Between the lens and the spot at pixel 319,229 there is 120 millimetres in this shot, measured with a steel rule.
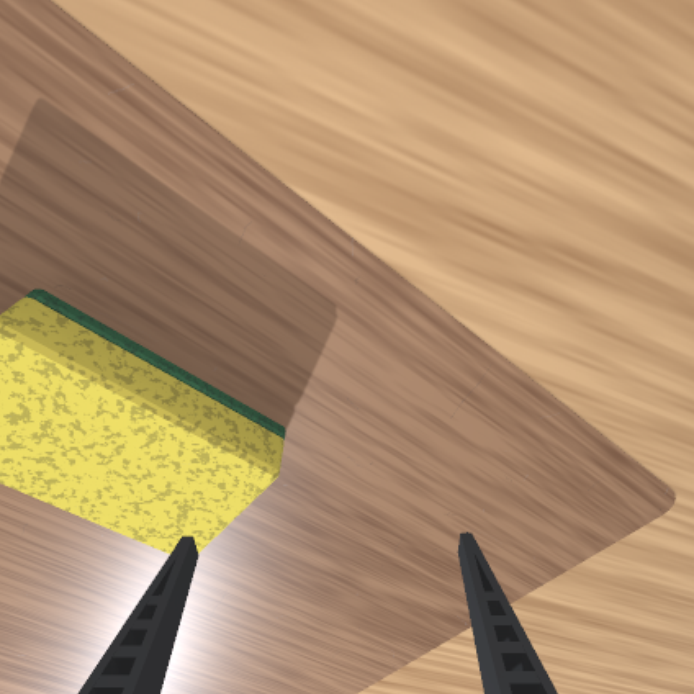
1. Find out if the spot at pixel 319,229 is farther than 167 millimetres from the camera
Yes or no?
no
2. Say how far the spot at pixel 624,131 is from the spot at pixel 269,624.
It comes to 234 millimetres.
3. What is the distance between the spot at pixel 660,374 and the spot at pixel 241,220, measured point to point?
Straight line: 135 millimetres.
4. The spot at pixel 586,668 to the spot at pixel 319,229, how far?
I get 267 millimetres.
